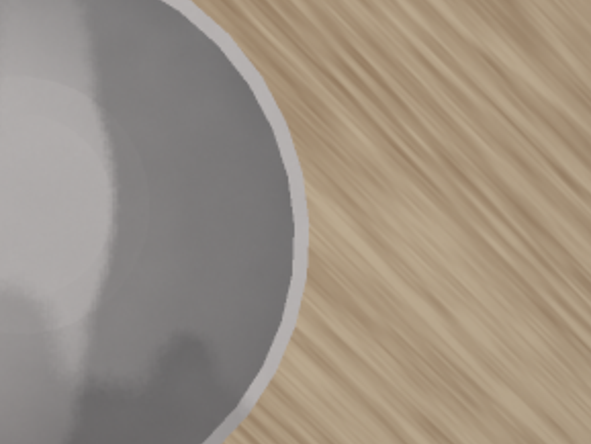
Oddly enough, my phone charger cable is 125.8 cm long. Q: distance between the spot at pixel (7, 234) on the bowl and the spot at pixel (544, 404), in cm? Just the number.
14.9
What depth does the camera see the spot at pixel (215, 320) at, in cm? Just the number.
21.1
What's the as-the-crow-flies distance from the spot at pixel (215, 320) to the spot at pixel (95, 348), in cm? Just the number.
3.4
